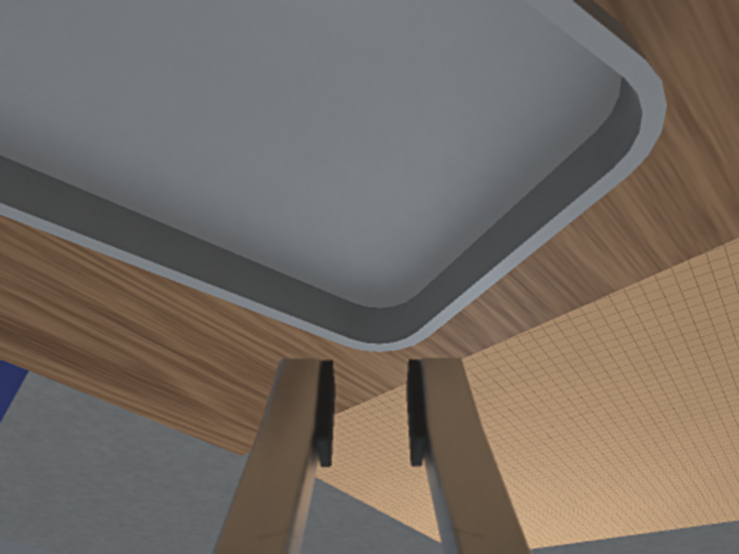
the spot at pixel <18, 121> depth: 22 centimeters
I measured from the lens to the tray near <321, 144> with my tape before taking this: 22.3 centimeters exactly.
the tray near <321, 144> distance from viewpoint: 22.3 centimeters
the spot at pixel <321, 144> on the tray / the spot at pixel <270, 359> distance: 17.9 centimeters
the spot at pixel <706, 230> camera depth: 25.4 centimeters
